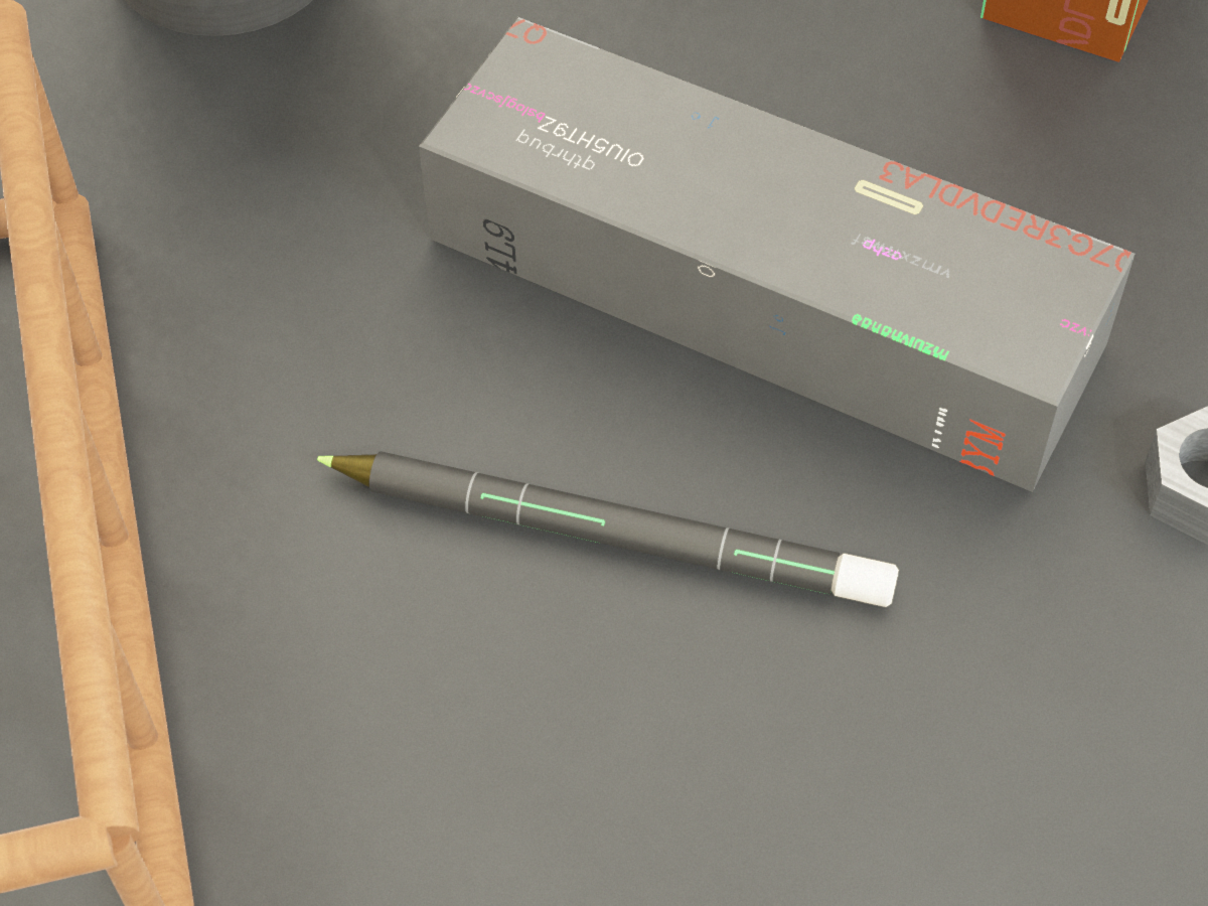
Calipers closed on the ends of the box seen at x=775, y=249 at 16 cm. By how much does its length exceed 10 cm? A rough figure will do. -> 6 cm.
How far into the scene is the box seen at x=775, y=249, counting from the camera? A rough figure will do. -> 48 cm.
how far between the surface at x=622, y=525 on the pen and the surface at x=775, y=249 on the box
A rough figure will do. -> 7 cm.
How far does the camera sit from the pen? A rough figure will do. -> 47 cm.
